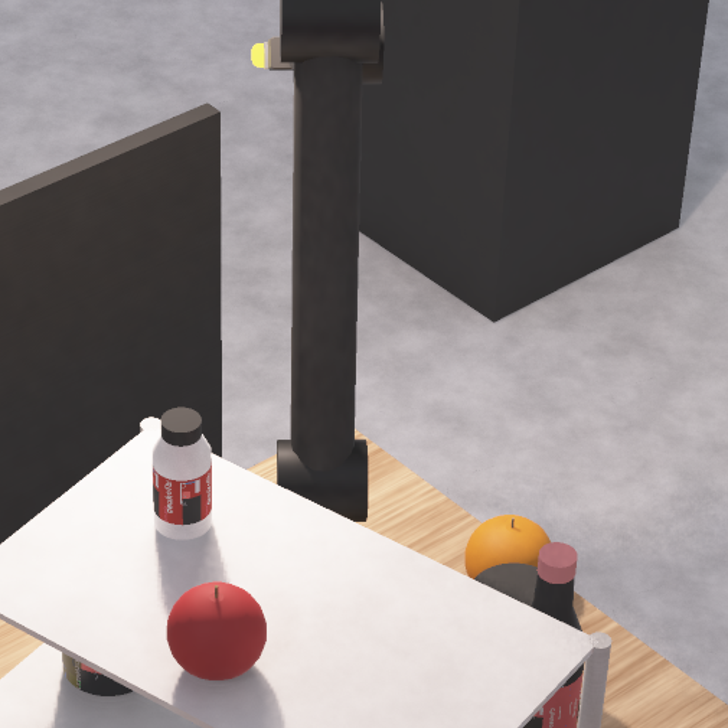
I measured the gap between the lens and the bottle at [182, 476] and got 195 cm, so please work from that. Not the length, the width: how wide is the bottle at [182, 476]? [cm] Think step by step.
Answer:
Depth = 195.0 cm (from the question)
Opposite edges: (153, 474), (211, 474)
Apparent size = 211 - 153 = 58 px
Focal length ≈ 2640 px
True size = depth * apparent size / focal length = 195.0 * 58 / 2640 = 4.3 cm
